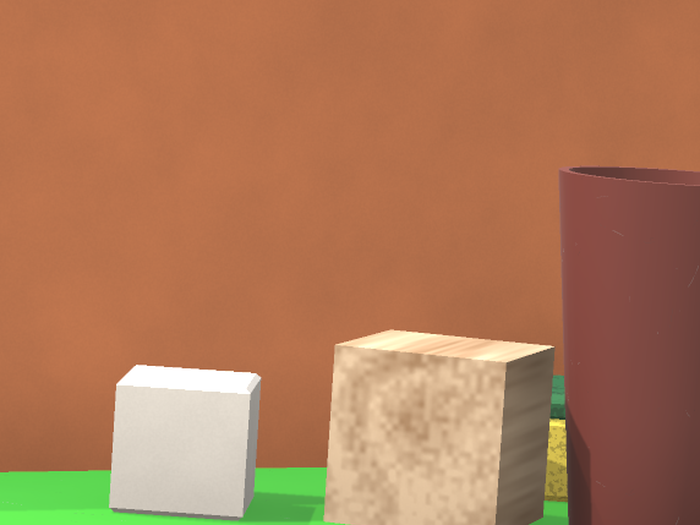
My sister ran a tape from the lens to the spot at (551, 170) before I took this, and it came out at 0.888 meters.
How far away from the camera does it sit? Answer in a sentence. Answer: Seen from the camera, the spot at (551, 170) lies at a depth of 0.888 meters.
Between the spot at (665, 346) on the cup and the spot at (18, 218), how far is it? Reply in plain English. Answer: Straight-line distance, the spot at (665, 346) on the cup to the spot at (18, 218): 0.155 meters.
